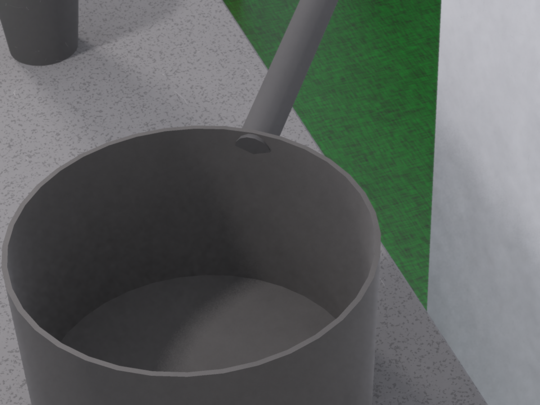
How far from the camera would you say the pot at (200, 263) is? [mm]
Approx. 984mm.

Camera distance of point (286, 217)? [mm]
Approx. 943mm.

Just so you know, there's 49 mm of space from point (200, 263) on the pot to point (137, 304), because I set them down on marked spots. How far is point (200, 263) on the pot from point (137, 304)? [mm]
49mm.

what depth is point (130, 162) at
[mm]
Approx. 964mm.

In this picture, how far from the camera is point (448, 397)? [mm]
Approx. 949mm.

